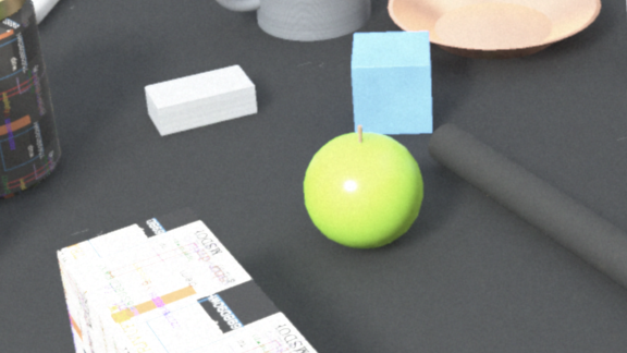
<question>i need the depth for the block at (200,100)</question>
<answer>85.2 centimetres</answer>
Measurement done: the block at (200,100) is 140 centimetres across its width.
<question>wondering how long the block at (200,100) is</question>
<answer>7.1 centimetres</answer>
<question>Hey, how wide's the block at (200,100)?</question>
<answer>About 3.5 centimetres, going by the photo. Is 140 centimetres a typo?</answer>
